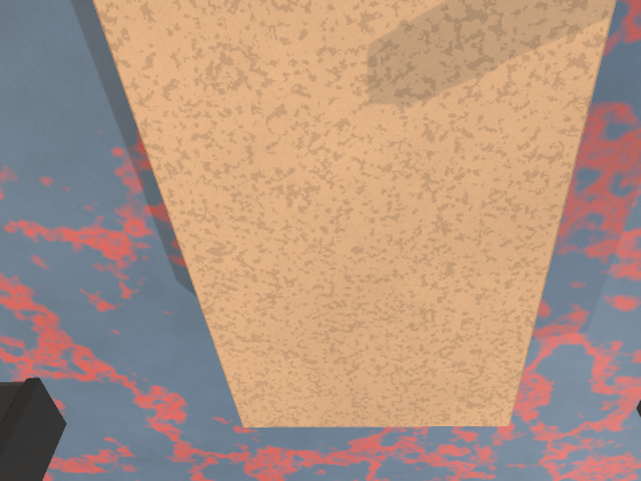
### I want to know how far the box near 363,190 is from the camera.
~144mm

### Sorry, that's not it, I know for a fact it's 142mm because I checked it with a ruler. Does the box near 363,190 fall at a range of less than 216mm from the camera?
Yes

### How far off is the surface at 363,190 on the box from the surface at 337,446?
~212mm

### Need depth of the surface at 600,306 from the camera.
~222mm

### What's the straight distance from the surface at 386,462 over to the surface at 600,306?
~161mm

